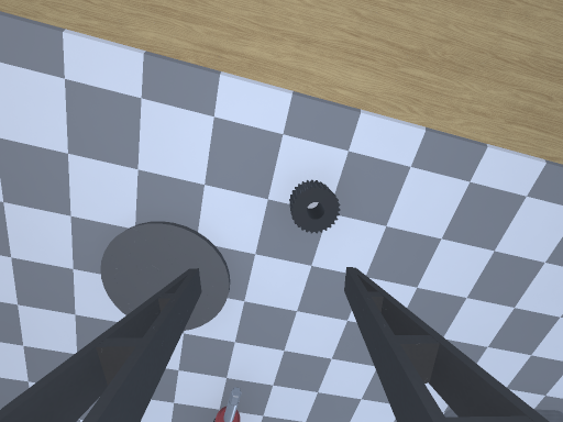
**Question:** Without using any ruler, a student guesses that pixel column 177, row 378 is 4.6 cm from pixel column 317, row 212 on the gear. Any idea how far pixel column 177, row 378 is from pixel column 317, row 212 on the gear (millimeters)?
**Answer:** 191 mm

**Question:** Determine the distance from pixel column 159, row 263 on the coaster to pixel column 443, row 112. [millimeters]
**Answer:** 1165 mm

